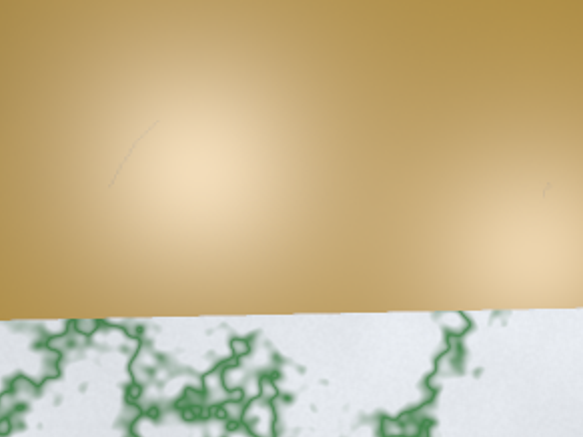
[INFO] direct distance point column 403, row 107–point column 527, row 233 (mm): 28
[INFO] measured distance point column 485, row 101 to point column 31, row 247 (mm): 73
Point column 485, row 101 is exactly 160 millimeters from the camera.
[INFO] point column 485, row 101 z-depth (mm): 160
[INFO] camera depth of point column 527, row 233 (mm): 158
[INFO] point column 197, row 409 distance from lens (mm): 154
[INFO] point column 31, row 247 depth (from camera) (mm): 155
